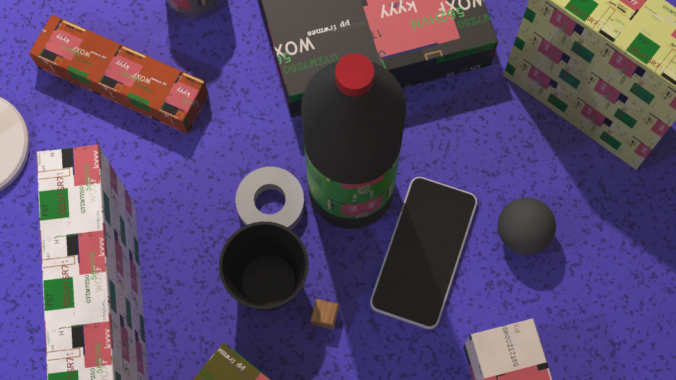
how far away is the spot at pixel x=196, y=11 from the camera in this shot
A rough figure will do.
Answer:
124 cm
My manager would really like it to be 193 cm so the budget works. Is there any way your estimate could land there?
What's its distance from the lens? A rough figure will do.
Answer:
124 cm
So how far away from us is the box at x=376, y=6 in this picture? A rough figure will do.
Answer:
119 cm
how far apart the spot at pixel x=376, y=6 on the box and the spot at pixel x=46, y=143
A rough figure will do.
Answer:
37 cm
